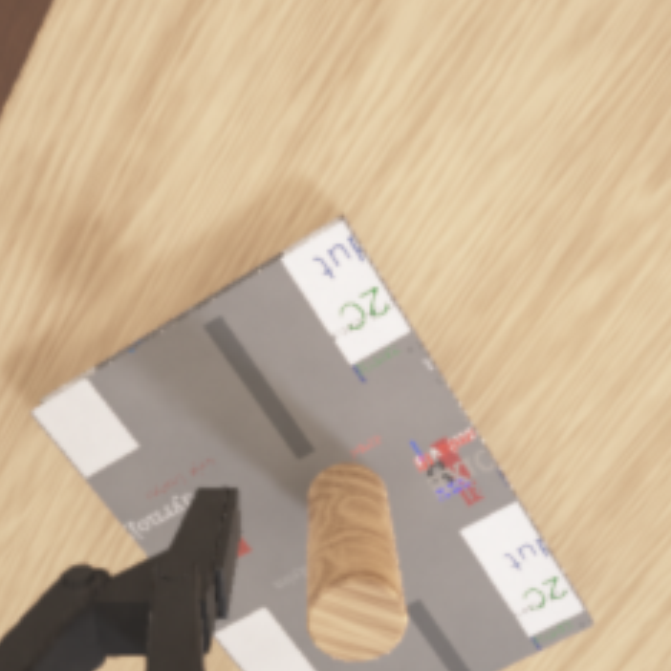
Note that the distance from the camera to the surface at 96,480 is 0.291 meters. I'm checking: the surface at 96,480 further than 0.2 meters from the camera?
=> yes
